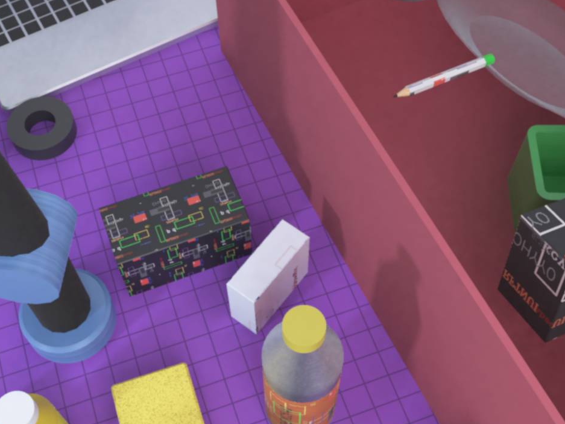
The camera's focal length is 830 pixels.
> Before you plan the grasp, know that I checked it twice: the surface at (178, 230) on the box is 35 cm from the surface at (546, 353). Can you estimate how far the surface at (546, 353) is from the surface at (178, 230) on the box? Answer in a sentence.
The vector from the surface at (178, 230) on the box to the surface at (546, 353) has a length of 35 cm.
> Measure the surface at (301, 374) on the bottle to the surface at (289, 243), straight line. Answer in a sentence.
Between the surface at (301, 374) on the bottle and the surface at (289, 243), the distance is 16.6 cm.
